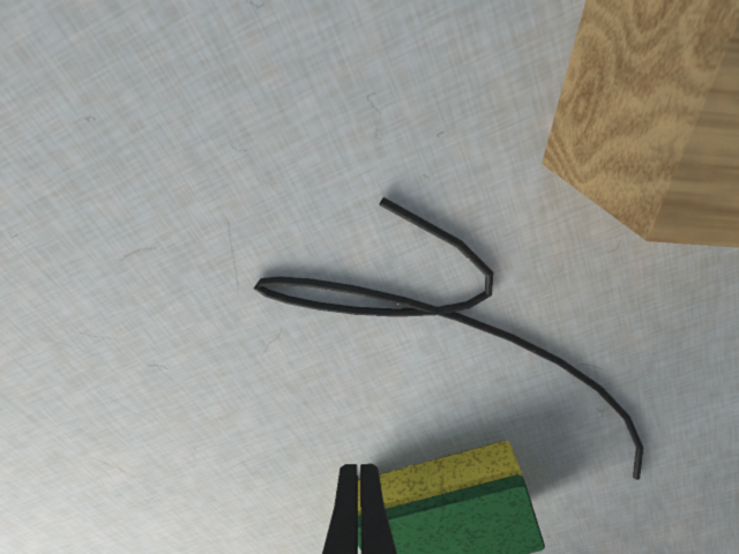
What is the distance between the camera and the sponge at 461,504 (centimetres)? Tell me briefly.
20.6 cm, roughly.
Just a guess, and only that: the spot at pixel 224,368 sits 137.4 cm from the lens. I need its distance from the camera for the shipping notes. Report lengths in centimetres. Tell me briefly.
Close to 19.6 cm.
